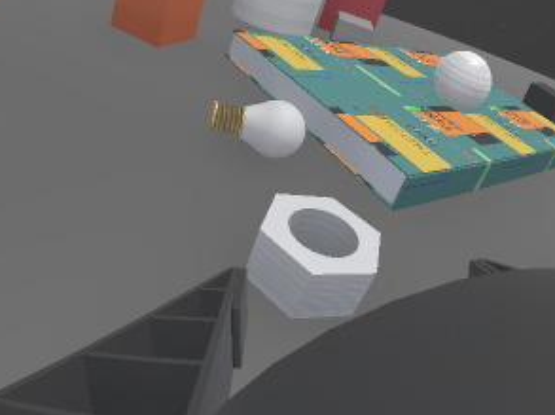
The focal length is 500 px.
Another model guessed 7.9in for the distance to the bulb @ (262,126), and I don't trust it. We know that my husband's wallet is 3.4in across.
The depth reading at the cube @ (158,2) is 11.2in.
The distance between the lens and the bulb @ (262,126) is 8.5in.
